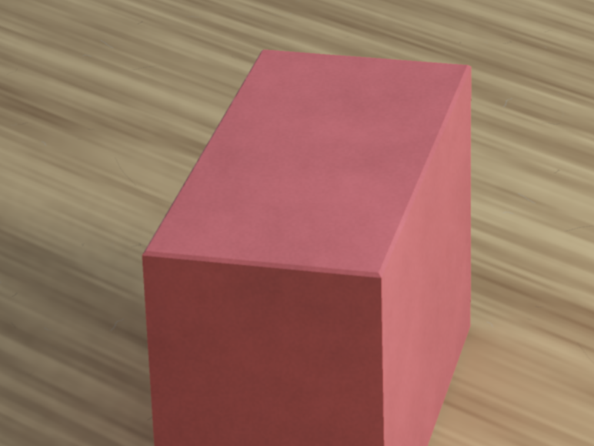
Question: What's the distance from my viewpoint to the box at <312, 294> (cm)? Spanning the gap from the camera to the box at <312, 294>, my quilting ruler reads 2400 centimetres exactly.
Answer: It looks closer to 61 centimetres, so I'd double-check that 2400 centimetres.

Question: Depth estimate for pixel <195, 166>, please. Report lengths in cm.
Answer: roughly 65 centimetres

